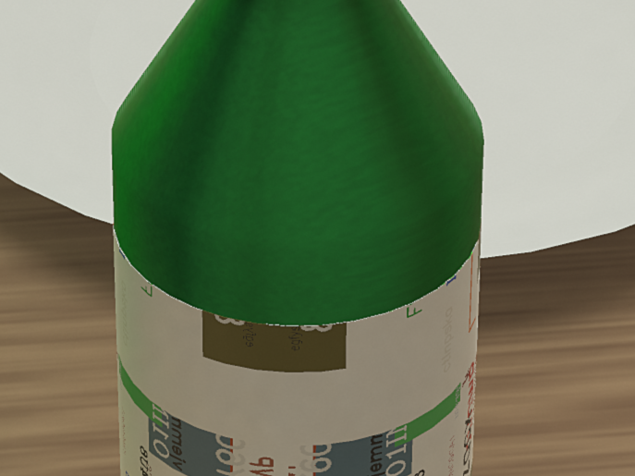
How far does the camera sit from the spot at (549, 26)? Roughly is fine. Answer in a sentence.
The camera sees the spot at (549, 26) at a depth of 38 inches.
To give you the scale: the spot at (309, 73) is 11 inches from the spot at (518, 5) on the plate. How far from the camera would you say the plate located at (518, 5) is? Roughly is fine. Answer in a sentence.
Seen from the camera, the plate located at (518, 5) lies at a depth of 36 inches.
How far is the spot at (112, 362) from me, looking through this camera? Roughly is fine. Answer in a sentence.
The camera sees the spot at (112, 362) at a depth of 32 inches.
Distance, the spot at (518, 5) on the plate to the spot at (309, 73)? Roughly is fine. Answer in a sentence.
The Euclidean distance from the spot at (518, 5) on the plate to the spot at (309, 73) measures 11 inches.
